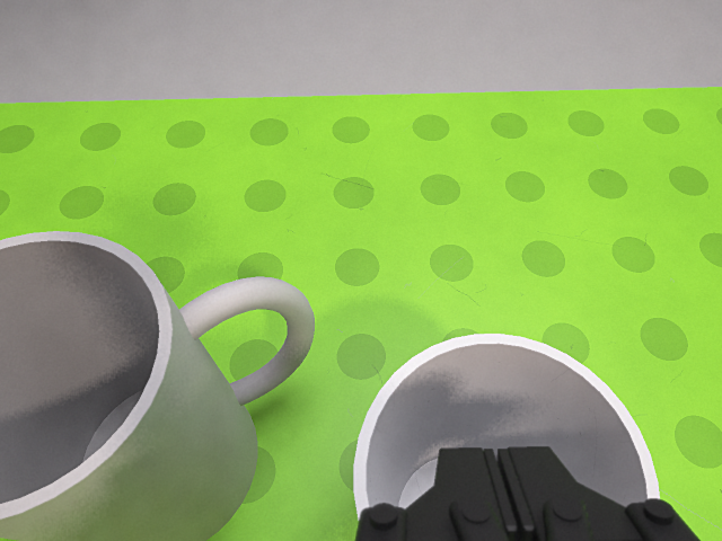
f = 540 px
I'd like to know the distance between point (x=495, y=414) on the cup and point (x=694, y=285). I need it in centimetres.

15.2 cm

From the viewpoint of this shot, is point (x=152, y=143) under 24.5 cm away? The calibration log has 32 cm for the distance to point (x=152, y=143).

No

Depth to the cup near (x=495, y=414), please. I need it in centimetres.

18.3 cm

